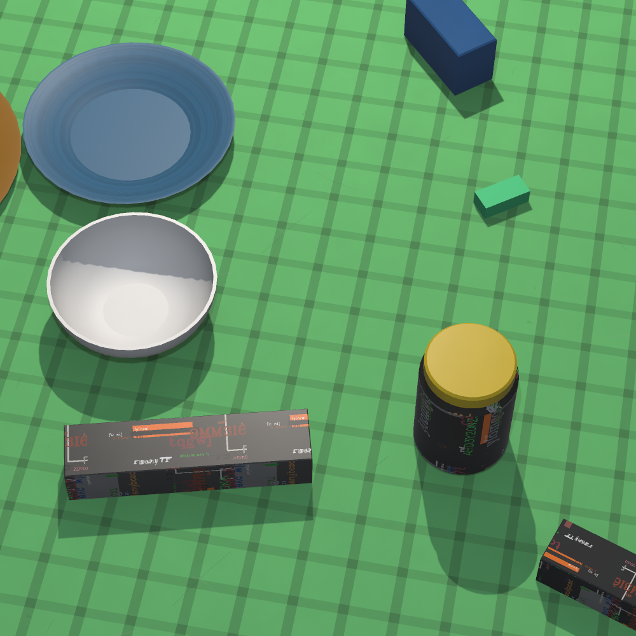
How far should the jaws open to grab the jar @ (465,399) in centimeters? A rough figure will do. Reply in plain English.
In reality, the jar @ (465,399) is 8cm wide.

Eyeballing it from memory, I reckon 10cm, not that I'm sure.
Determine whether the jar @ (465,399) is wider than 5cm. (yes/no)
Yes

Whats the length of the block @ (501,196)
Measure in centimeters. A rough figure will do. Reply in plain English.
The span of the block @ (501,196) along its longest direction is 5cm.

